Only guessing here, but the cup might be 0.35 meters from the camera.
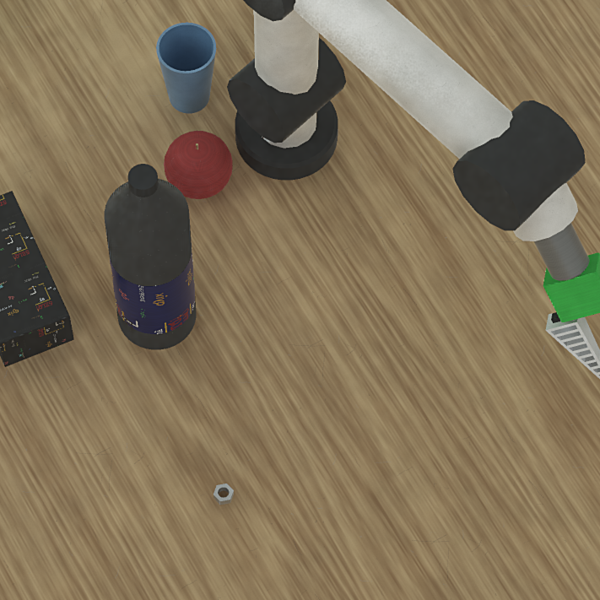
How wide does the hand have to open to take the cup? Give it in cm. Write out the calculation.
Distance from the camera ≈ 277.6 cm
Endpoints: (161, 68), (213, 68)
Apparent size = 213 − 161 = 52 px
Focal length ≈ 2460 px
Actual size = distance from the camera × apparent size ÷ focal length = 277.6 × 52 ÷ 2460 = 5.9 cm
